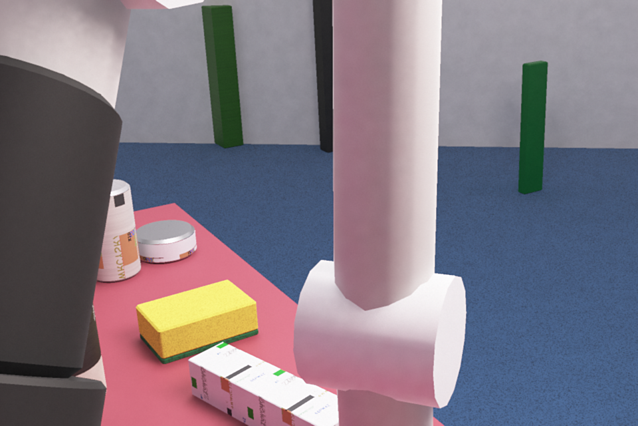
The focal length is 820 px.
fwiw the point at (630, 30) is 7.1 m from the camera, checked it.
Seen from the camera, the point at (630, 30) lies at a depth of 7.1 m.
